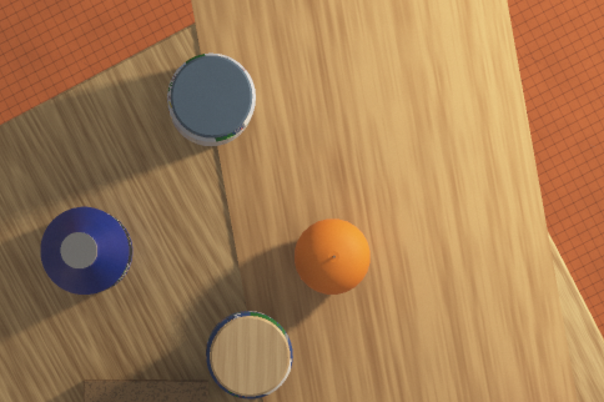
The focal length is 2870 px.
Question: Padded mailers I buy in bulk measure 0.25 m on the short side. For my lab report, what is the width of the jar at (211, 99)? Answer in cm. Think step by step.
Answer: Distance ~ 252.9 cm
Edges: (167, 99), (255, 99)
Span in pixels = 255 - 167 = 88 px
Real span = distance * span in pixels / focal length = 252.9 * 88 / 2870 = 7.8 cm
